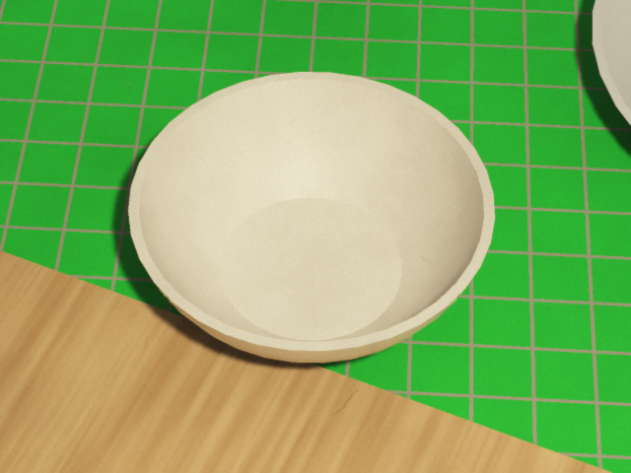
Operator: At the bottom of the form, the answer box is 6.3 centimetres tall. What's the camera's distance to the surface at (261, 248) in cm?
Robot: About 52 centimetres.
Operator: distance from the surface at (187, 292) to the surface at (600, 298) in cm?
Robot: About 12.2 centimetres.
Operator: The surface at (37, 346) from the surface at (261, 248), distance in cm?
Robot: About 7.2 centimetres.
